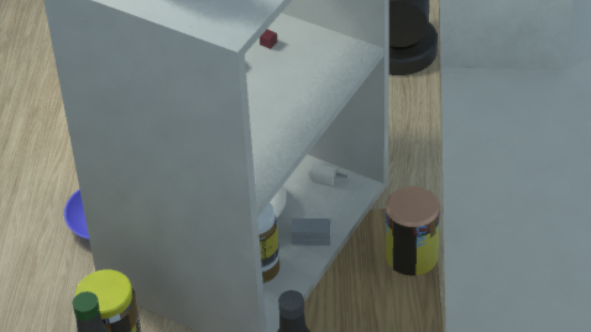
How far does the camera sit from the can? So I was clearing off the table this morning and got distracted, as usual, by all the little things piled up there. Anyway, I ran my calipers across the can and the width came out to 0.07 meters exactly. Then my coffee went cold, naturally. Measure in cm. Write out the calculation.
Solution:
Physical span ≈ 7.0 cm (from the question)
Endpoints: (386, 231), (438, 231)
Span in the image = 438 − 386 = 52 px
Focal length ≈ 1500 px
Distance from the camera = focal length × physical span ÷ span in the image = 1500 × 7.0 ÷ 52 = 201.9 cm
